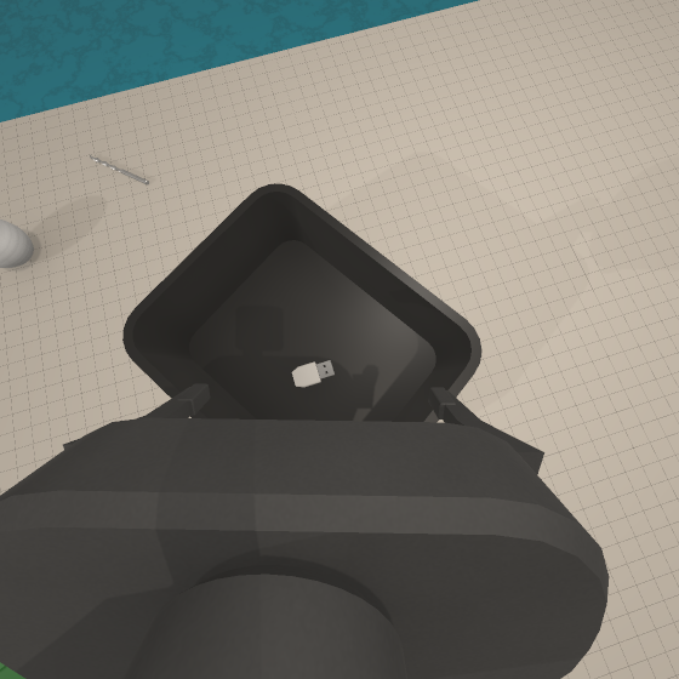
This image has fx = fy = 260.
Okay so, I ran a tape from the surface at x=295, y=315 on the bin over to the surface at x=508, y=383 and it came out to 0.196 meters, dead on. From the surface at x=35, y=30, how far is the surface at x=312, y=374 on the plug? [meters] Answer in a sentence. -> As the crow flies, the surface at x=312, y=374 on the plug to the surface at x=35, y=30 is 2.217 meters.
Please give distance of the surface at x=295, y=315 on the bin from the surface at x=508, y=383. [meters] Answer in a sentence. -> Measured in 3D, the distance from the surface at x=295, y=315 on the bin to the surface at x=508, y=383 is 0.196 meters.
